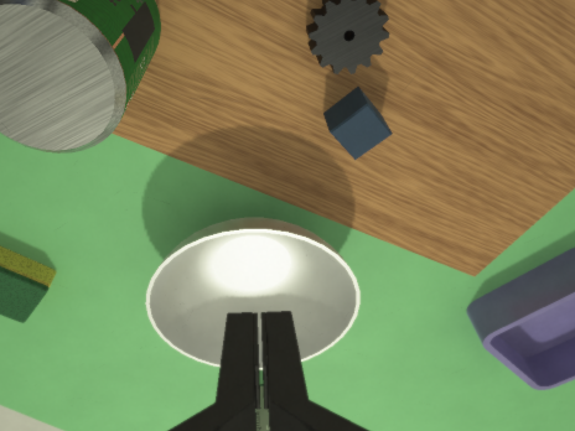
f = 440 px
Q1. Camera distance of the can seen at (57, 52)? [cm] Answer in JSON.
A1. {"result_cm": 17.1}

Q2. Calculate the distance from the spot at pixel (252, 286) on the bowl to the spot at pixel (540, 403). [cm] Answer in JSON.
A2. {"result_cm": 44.6}

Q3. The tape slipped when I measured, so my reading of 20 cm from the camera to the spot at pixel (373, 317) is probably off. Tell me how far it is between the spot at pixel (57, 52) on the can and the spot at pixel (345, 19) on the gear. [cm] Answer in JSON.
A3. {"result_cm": 16.7}

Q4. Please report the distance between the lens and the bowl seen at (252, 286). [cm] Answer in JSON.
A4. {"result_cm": 42.6}

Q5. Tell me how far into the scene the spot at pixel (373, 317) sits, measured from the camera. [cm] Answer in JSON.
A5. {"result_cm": 47.6}

